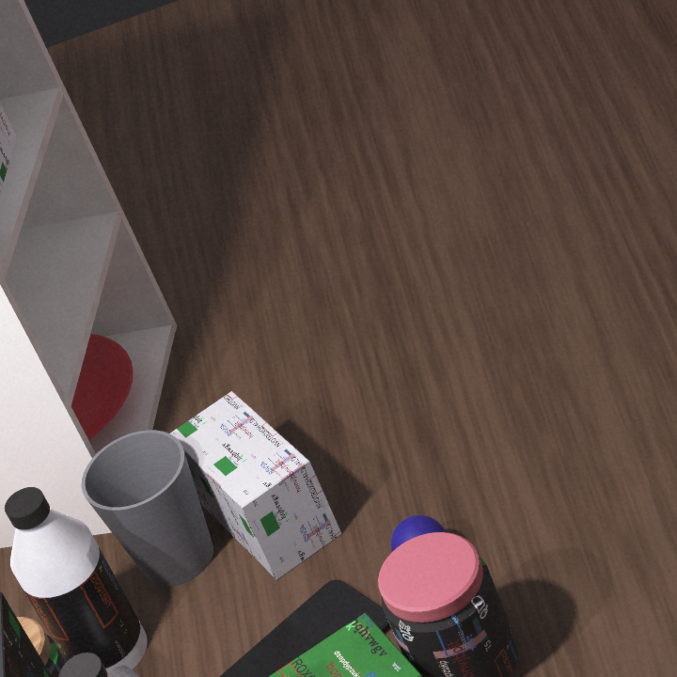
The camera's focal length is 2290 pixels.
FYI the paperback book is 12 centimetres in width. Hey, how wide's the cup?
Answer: 7 centimetres.
